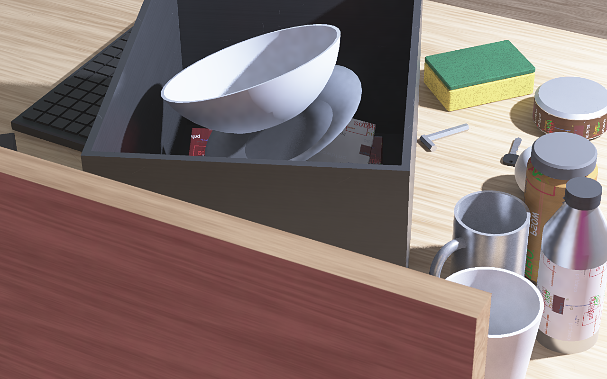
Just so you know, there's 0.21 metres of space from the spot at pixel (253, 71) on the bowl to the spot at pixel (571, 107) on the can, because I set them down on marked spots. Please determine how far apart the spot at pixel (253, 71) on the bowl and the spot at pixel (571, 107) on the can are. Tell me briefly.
0.21 metres
